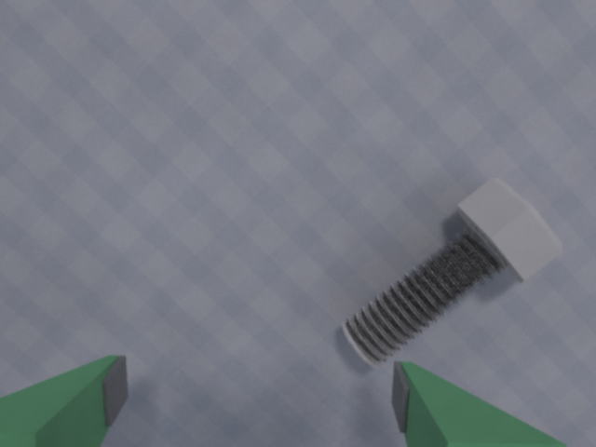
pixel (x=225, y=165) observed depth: 185 mm
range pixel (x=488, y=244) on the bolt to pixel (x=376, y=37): 77 mm
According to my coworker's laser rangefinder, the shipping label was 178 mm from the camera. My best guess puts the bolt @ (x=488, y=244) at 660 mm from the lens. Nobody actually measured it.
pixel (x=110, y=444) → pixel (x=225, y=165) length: 123 mm
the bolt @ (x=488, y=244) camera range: 167 mm
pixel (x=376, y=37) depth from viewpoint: 175 mm
